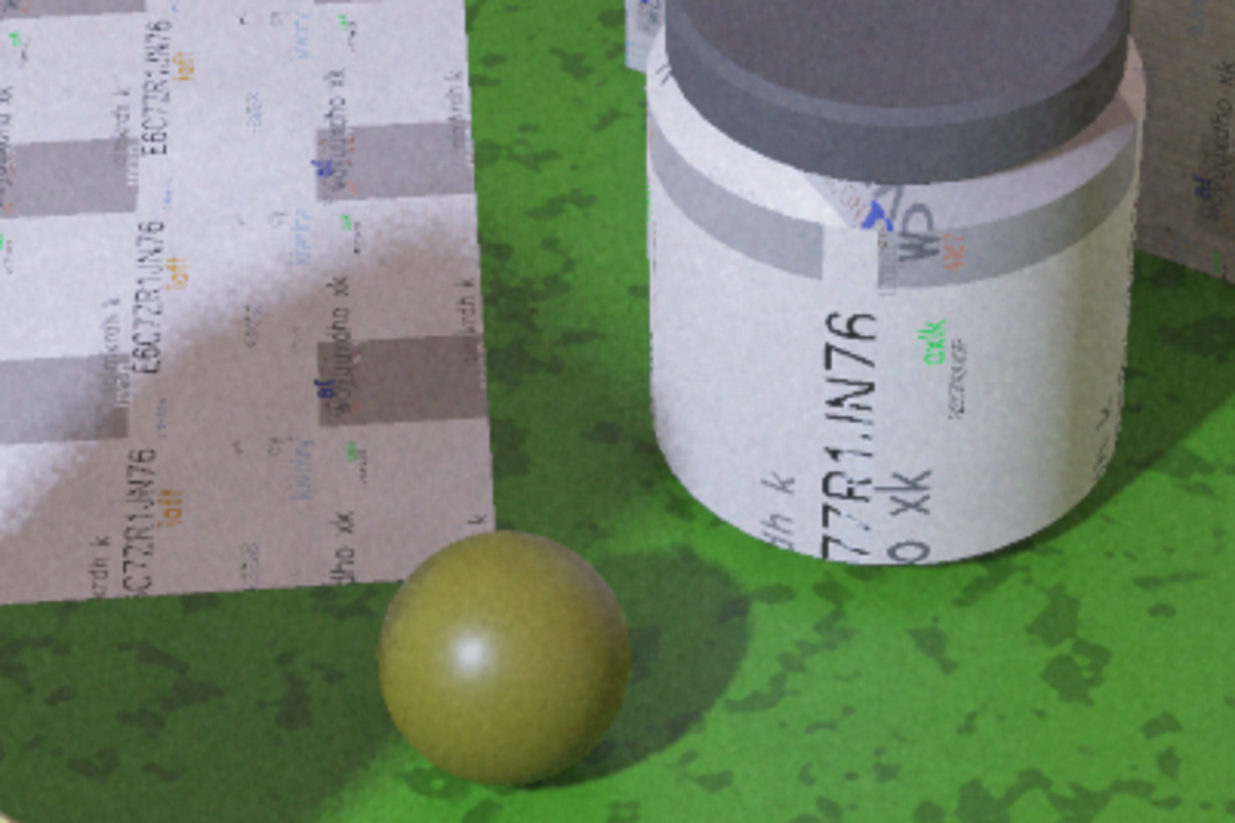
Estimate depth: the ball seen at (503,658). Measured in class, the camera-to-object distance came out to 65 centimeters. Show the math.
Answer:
Depth ~ 65.0 cm (as stated)
There's nothing to calculate: the depth is 65.0 cm.
